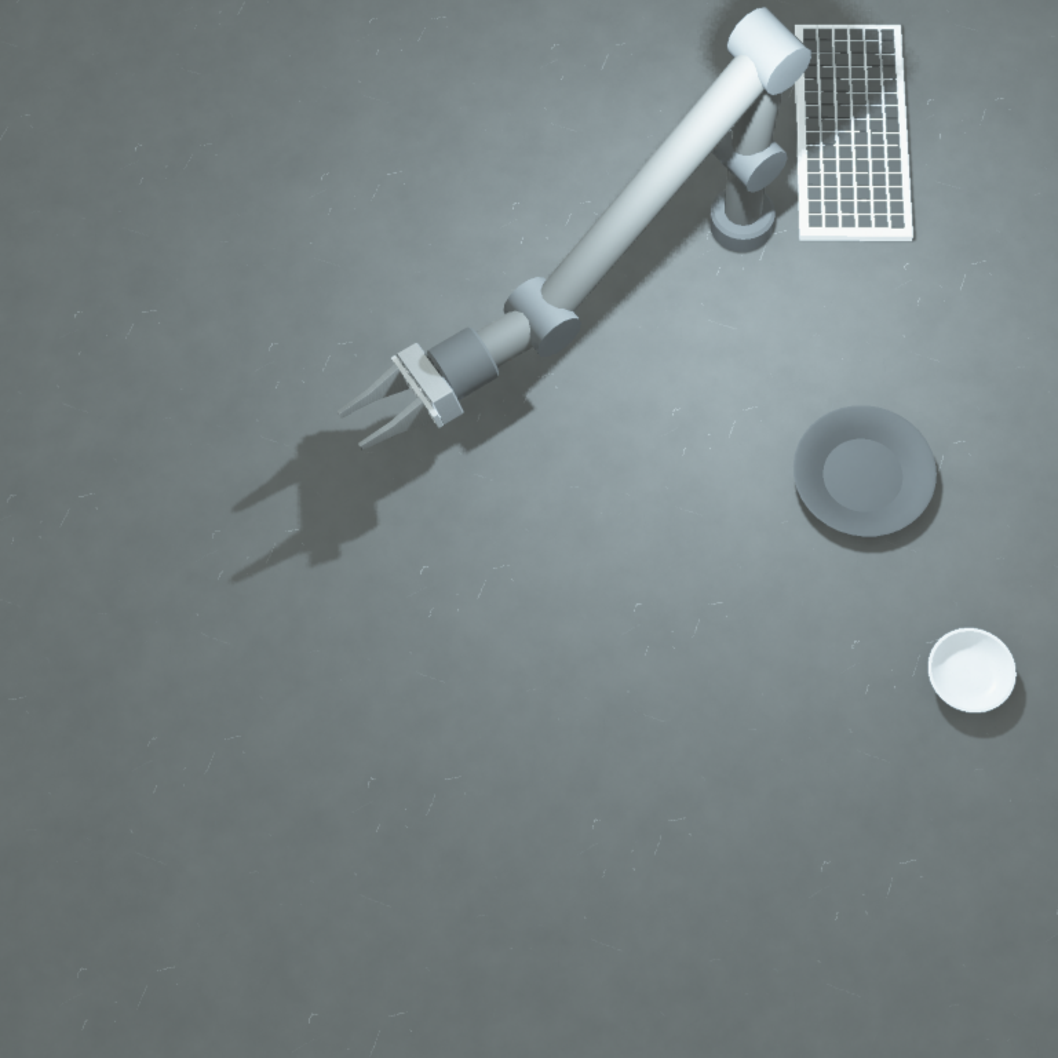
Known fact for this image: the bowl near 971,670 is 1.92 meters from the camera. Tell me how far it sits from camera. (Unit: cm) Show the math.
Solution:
Depth = 192.0 cm (as stated)
Answer: 192.0 cm
